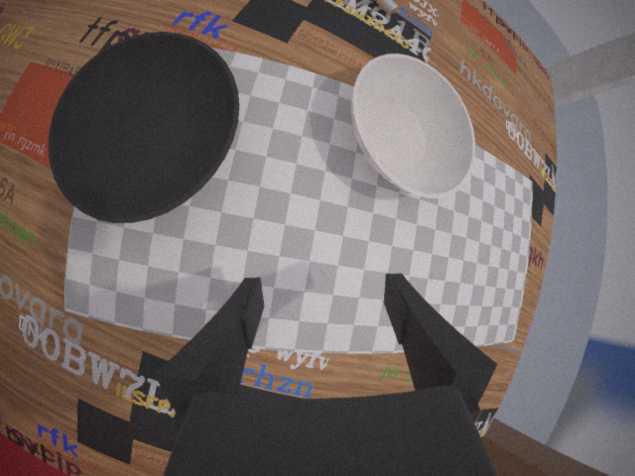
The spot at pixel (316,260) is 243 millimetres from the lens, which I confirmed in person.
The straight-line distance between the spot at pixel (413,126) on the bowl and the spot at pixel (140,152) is 266 millimetres.
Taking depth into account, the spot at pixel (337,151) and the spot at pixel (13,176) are 327 millimetres apart.
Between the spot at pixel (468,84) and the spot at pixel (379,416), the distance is 420 millimetres.
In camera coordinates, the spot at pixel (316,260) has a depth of 243 millimetres.
